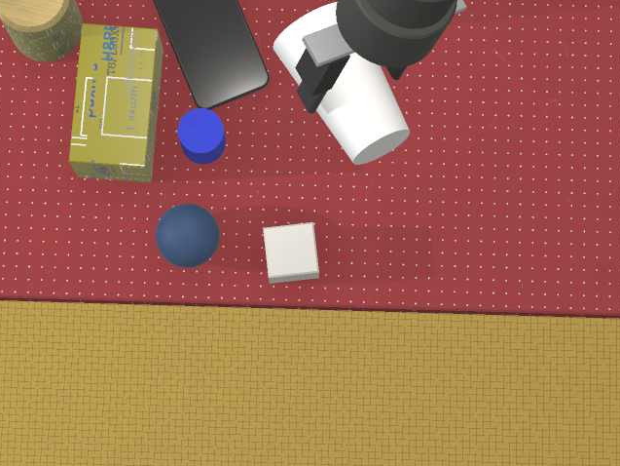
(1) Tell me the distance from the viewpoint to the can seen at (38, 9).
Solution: 1.78 m
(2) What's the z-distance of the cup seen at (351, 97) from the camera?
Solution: 1.5 m
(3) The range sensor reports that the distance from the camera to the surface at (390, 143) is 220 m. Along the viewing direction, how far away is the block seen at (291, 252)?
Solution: 1.83 m
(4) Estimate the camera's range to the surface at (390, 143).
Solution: About 1.52 m, going by the photo. Is 220 m a typo?
